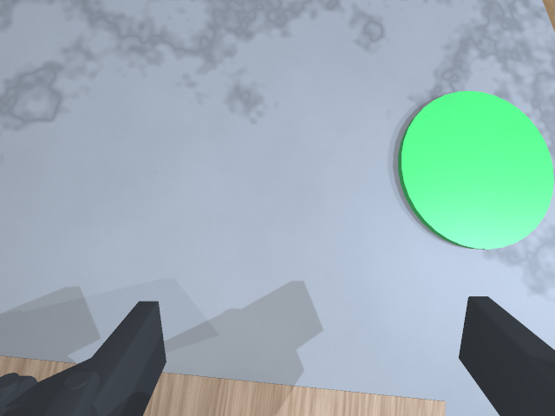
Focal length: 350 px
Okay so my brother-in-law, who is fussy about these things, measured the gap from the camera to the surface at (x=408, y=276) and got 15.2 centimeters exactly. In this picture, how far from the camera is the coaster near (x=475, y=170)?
The camera is 15.9 centimeters from the coaster near (x=475, y=170).
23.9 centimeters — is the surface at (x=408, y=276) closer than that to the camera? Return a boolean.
True
